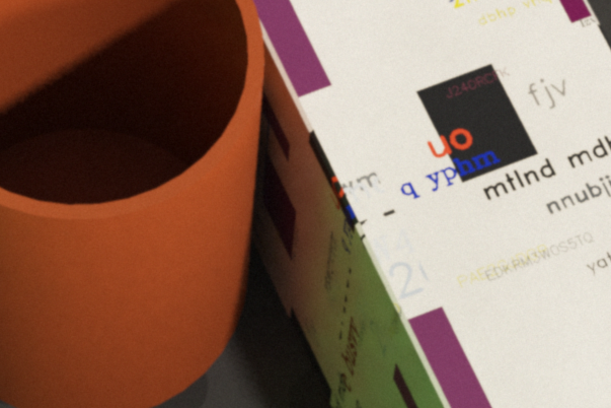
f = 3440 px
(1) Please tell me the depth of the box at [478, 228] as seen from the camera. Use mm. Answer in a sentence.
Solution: The box at [478, 228] sits 643 millimeters from the camera.
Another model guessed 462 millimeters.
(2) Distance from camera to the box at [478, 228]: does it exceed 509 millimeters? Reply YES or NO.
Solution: YES
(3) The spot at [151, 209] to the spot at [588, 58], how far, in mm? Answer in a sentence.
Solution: Measured point to point, the spot at [151, 209] and the spot at [588, 58] are 91 millimeters apart.
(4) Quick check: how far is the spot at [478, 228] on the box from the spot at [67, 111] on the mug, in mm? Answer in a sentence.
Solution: The 3D distance between the spot at [478, 228] on the box and the spot at [67, 111] on the mug comes to 125 millimeters.
